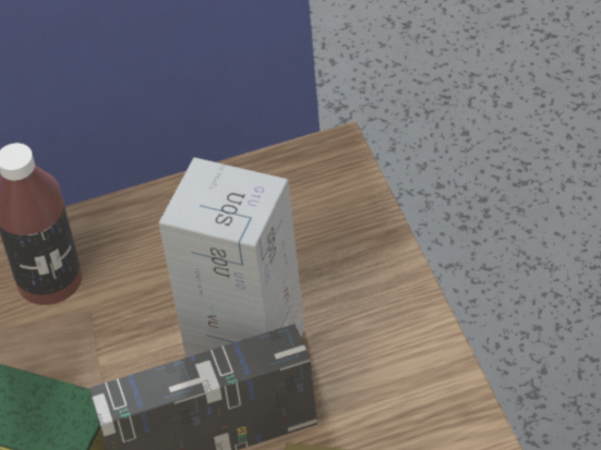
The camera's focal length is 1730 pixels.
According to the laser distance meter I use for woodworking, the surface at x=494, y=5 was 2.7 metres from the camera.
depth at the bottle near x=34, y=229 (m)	1.38
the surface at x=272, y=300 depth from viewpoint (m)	1.31
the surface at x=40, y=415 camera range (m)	1.34
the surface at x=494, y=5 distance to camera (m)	2.7
